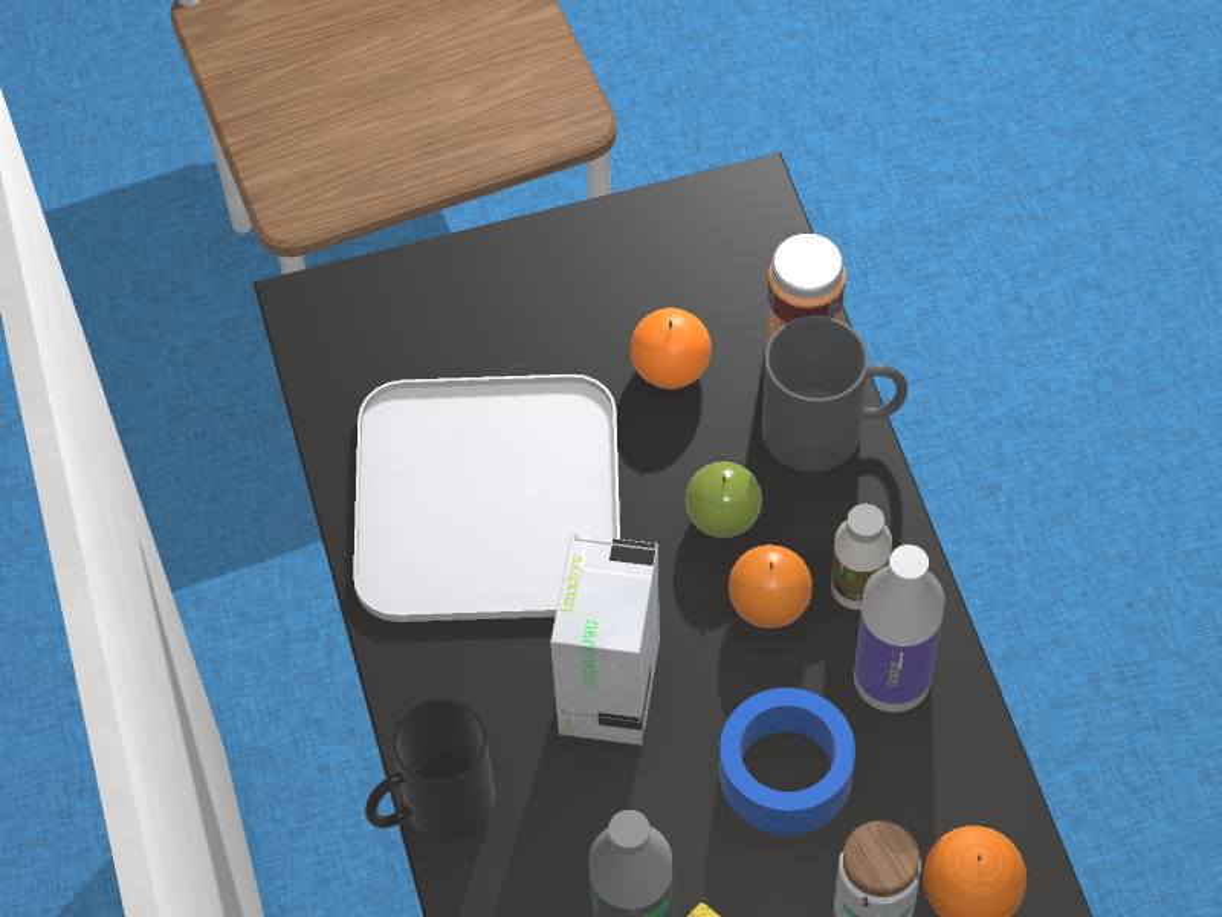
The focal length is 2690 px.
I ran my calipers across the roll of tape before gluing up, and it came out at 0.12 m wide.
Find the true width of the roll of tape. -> 0.12 m
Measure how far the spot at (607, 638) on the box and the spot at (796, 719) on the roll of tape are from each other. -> 0.23 m
